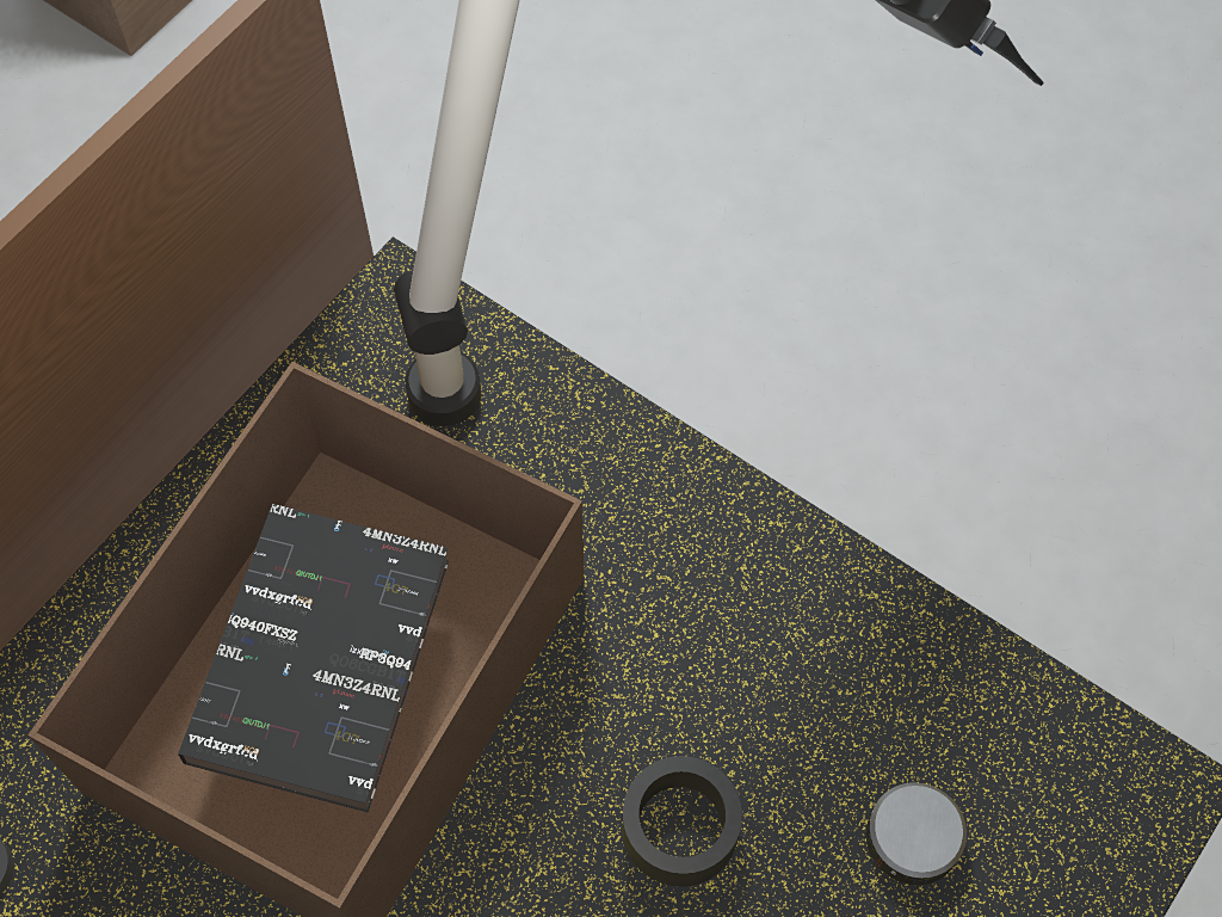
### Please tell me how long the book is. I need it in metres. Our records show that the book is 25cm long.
0.25 m.

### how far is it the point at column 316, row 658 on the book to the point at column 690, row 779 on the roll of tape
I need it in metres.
Around 0.35 m.

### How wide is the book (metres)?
Around 0.17 m.

